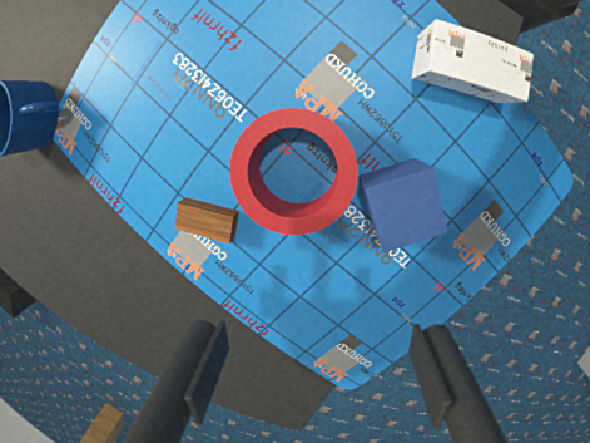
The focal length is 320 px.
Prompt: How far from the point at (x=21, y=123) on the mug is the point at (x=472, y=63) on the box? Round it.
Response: 18 inches

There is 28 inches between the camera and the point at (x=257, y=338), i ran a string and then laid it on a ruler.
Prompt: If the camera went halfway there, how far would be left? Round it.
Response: 14 inches

